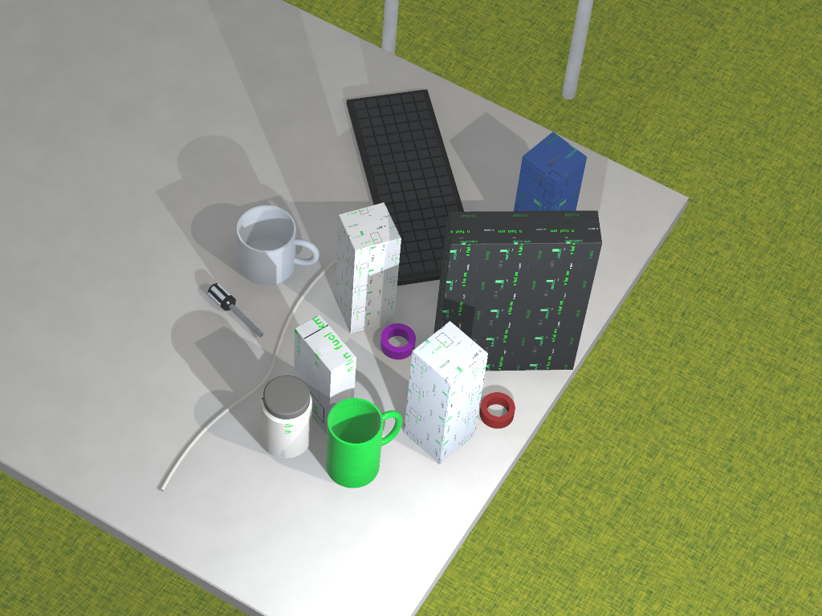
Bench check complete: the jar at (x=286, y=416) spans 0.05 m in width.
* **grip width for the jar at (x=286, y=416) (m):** 0.05
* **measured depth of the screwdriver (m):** 2.12
